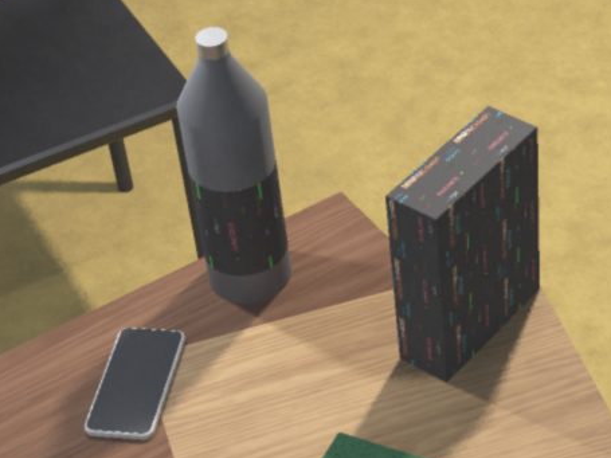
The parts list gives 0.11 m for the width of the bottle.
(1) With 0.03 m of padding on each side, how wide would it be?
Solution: 0.17 m
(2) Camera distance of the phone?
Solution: 2.32 m
